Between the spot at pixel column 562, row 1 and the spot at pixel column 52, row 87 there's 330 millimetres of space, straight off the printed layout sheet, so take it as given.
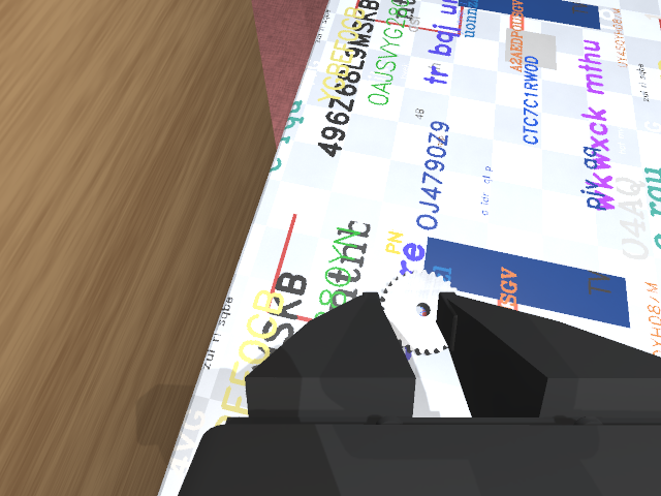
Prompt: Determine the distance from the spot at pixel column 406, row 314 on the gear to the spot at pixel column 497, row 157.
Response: I get 102 millimetres.

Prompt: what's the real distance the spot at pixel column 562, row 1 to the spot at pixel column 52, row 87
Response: I get 330 millimetres.

